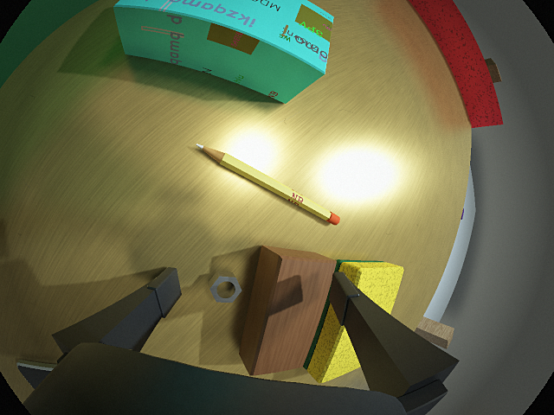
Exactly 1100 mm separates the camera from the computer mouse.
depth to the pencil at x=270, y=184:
111 mm.
